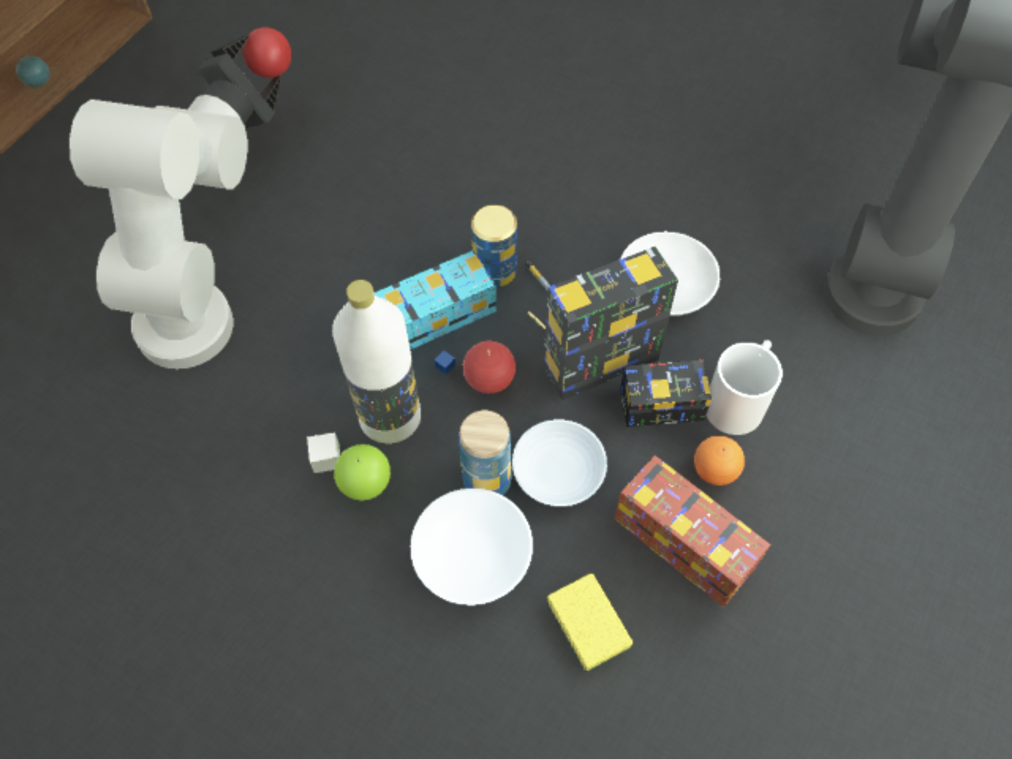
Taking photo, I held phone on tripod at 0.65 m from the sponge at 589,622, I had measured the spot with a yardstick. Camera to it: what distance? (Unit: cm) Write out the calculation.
Depth = 65.0 cm (your figure)
Answer: 65.0 cm
